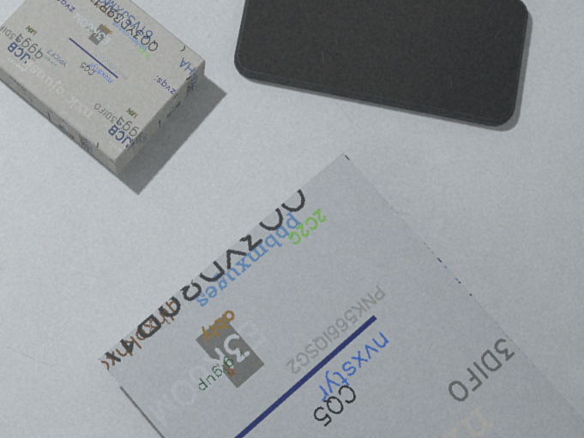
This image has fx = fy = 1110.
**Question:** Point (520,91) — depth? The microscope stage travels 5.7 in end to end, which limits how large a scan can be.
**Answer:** Approximately 23.1 in.

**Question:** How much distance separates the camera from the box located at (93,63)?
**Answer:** 21.2 in from the camera.

